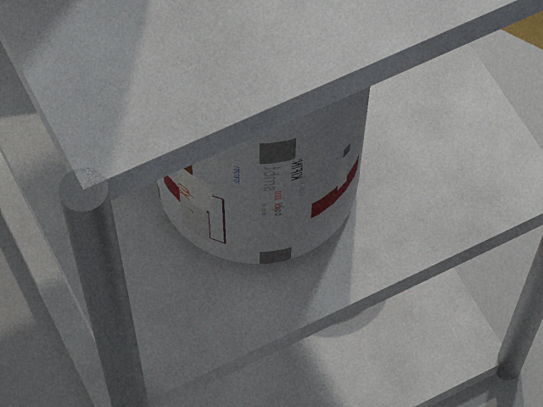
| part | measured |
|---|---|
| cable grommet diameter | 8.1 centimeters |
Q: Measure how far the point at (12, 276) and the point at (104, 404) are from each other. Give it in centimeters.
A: 9.8
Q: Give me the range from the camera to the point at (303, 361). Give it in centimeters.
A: 80
